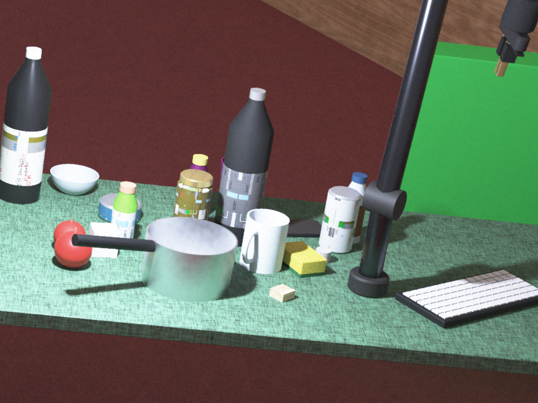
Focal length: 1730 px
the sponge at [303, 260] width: 0.09 metres.
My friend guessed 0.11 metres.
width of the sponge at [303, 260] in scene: 0.09 metres.
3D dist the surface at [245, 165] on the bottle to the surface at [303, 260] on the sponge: 0.22 metres.
